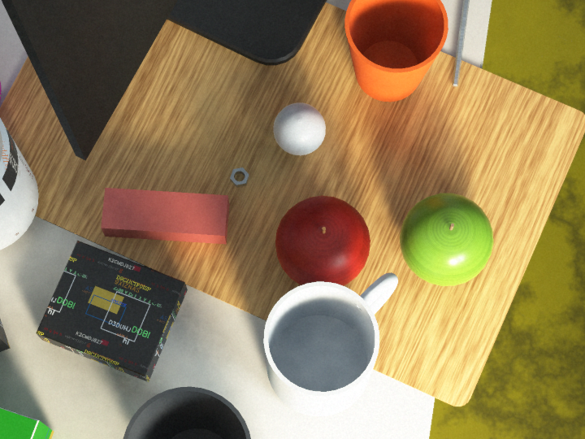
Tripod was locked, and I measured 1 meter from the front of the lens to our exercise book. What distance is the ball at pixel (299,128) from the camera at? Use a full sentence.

The range from the camera to the ball at pixel (299,128) is 1.072 meters.

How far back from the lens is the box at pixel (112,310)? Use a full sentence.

The distance between the lens and the box at pixel (112,310) is 1.049 meters.

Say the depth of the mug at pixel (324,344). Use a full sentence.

The camera sees the mug at pixel (324,344) at a depth of 1.065 meters.

